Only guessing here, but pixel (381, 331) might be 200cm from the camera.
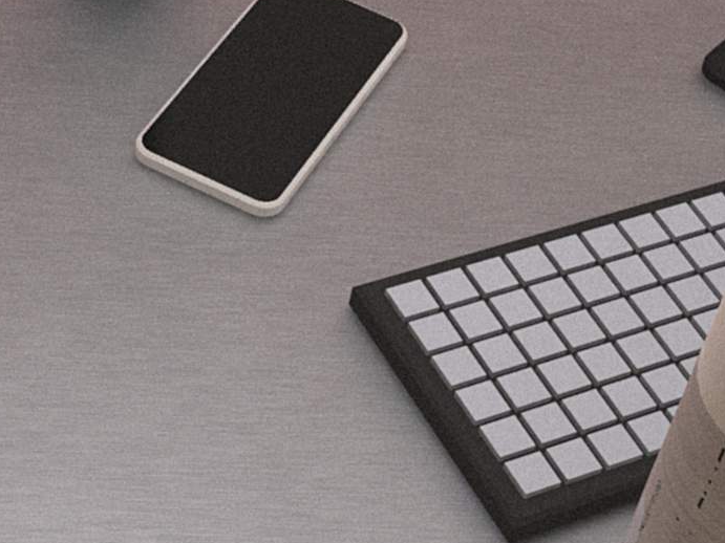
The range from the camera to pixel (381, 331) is 92.6cm.
